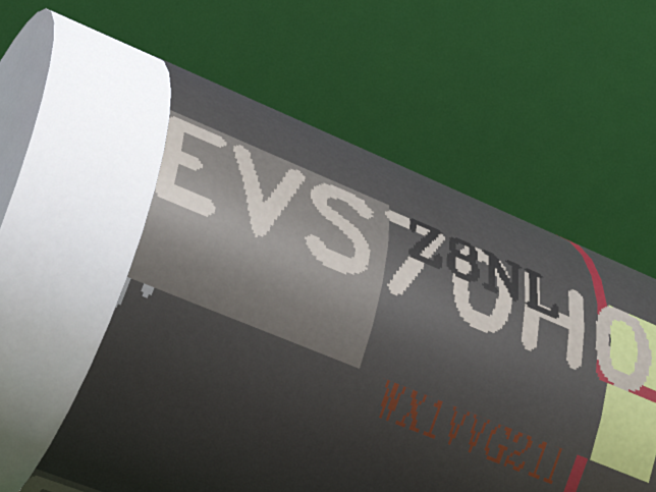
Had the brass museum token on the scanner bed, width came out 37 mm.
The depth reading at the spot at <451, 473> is 227 mm.
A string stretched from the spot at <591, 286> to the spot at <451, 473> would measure 34 mm.
